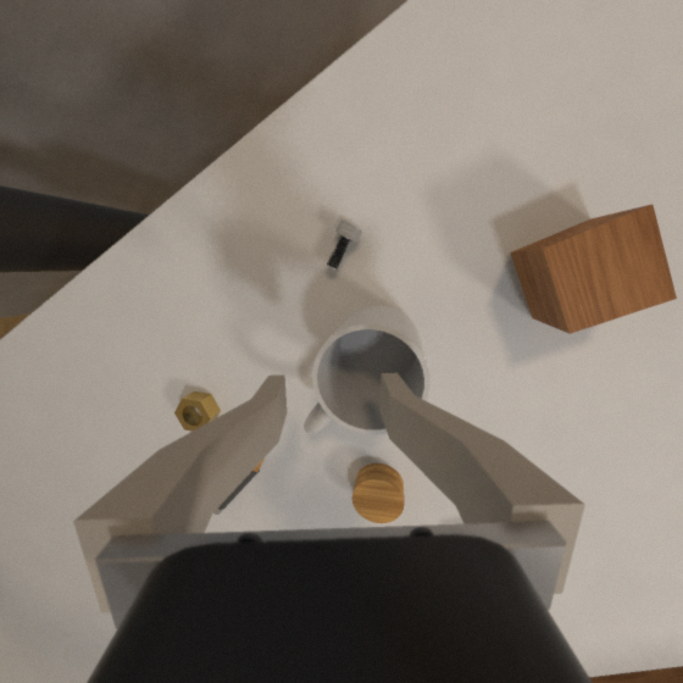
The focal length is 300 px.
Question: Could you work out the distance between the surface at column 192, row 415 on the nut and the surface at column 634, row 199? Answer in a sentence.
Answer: It's about 37.8 cm.

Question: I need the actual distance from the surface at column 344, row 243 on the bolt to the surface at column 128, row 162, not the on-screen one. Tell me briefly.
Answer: Estimated: 66.9 cm.

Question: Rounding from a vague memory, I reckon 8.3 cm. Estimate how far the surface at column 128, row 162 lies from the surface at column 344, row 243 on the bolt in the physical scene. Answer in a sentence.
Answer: That's roughly 66.9 cm.

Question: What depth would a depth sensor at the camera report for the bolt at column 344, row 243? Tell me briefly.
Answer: About 21.7 cm.

